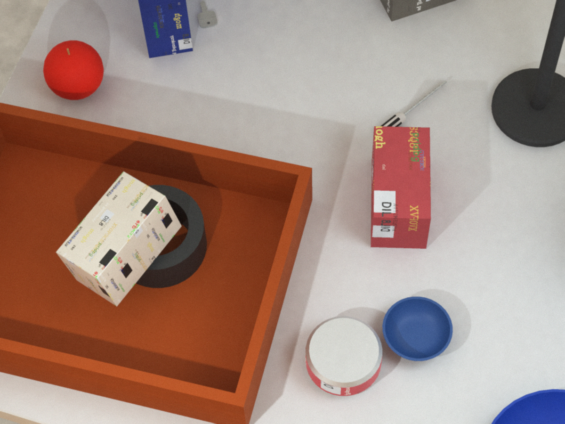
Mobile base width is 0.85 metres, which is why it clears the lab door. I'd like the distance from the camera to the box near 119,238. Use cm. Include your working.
Physical span ≈ 9.1 cm
Opposite edges: (89, 212), (151, 262)
Apparent span = sqrt((151 - 89)^2 + (262 - 212)^2) = 80 px
Focal length ≈ 1310 px
Distance from the camera = focal length * physical span / apparent span = 1310 * 9.1 / 80 = 149.0 cm
